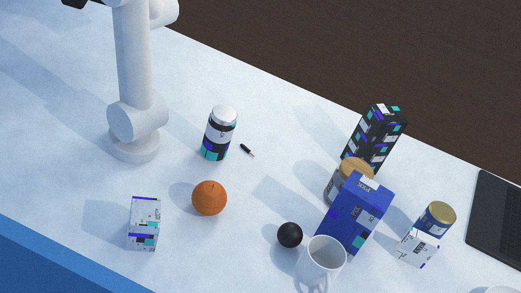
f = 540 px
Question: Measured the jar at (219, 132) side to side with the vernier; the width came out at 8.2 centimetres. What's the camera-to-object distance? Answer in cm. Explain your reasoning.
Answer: Physical span = 8.2 cm (given)
Endpoints: (205, 128), (231, 136)
Span in pixels = sqrt((231 - 205)**2 + (136 - 128)**2) = 27 px
Distance from the camera = focal length * physical span / span in pixels = 540 * 8.2 / 27 = 164.0 cm
